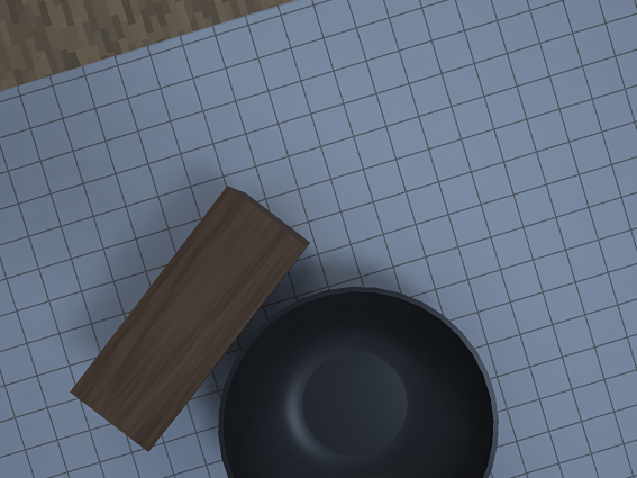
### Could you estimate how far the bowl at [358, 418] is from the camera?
~34.7 cm

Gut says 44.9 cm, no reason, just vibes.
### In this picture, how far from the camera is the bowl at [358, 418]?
~34.7 cm

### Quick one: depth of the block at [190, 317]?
~28.6 cm

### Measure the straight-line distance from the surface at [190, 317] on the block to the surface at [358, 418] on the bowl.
~13.7 cm

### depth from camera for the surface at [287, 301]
~35 cm

